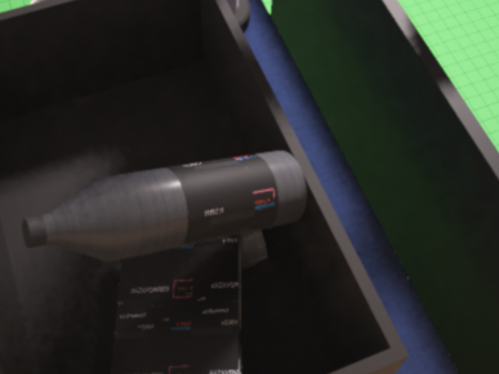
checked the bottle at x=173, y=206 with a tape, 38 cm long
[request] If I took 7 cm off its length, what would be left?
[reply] That would be 31 cm.
